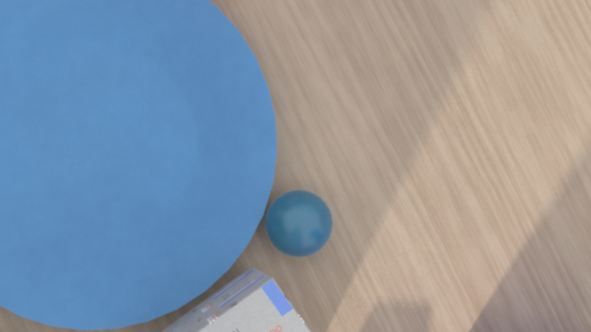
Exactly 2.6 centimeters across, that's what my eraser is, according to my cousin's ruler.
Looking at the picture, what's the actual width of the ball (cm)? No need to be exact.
4 centimeters
